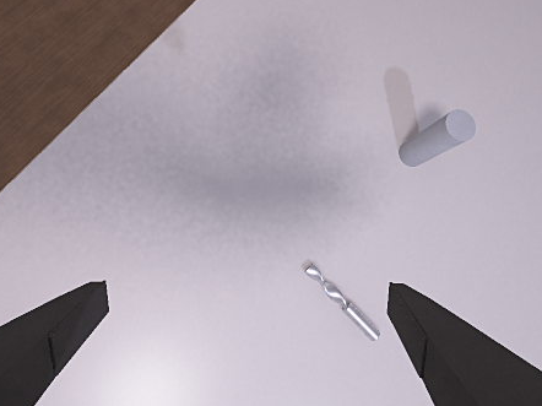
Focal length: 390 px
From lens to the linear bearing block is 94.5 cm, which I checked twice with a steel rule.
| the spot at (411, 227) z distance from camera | 38.7 cm |
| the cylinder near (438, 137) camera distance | 33.5 cm |
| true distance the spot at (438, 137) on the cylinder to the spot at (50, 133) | 117 cm |
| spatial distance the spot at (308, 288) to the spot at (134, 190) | 17.8 cm |
